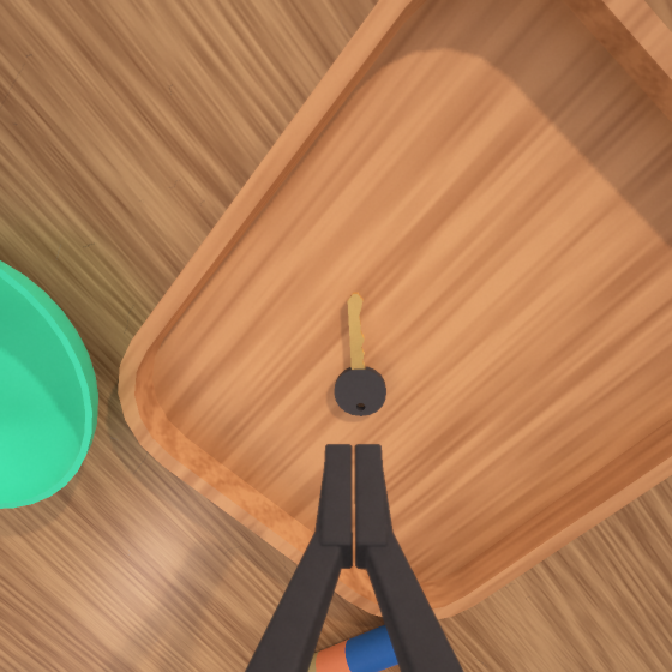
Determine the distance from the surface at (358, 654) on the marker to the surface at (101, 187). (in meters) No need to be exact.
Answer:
approx. 0.26 metres
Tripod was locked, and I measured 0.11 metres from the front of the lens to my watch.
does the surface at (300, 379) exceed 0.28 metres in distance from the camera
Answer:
no
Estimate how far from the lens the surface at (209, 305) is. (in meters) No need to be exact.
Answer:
approx. 0.19 metres
